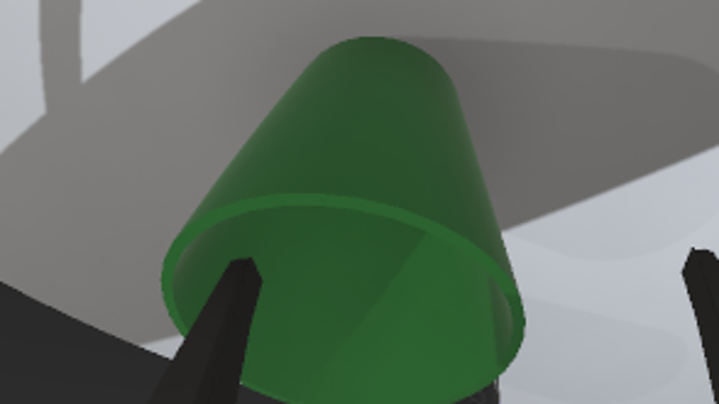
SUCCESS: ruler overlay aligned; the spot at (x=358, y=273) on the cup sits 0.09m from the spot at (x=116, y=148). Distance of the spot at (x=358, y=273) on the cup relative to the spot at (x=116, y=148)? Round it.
That's given as 0.09m.
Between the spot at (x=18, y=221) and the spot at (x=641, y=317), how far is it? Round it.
0.25m
